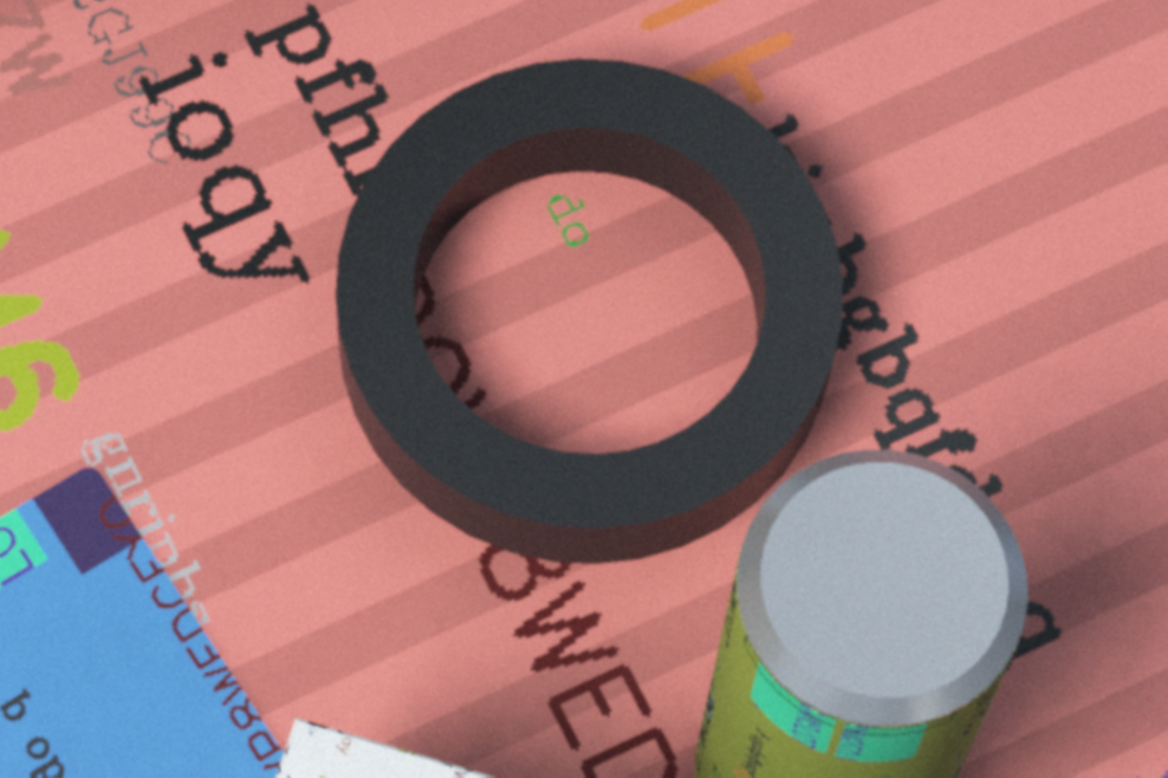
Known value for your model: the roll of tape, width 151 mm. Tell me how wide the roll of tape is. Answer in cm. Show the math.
Real span ≈ 15.1 cm (given)
No estimate is needed, so the answer is 15.1 cm.
